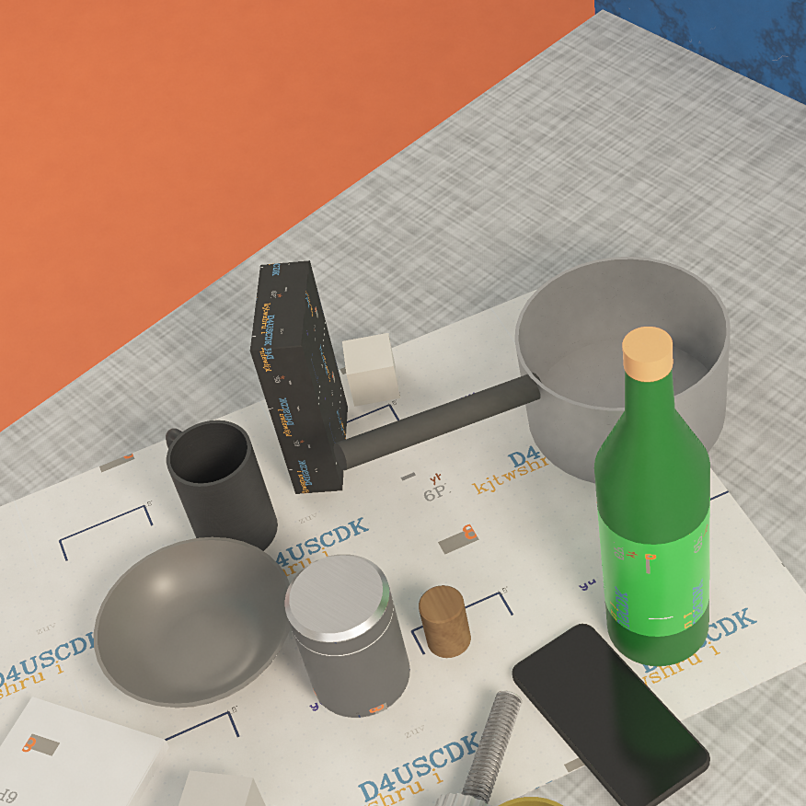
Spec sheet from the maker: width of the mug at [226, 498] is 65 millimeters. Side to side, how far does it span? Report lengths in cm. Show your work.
True span = 6.5 cm (from the question)
There's nothing to calculate: the width is 6.5 cm.
